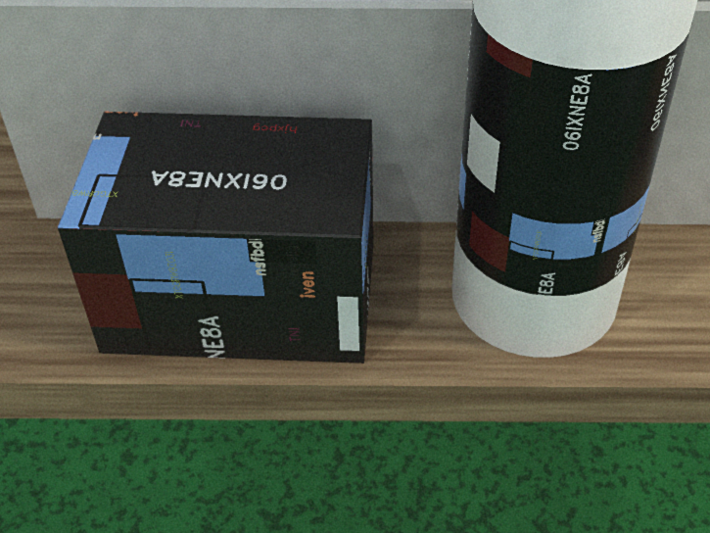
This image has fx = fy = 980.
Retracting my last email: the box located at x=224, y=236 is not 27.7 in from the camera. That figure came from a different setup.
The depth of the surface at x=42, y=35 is 16.4 in.
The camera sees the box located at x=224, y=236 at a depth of 14.7 in.
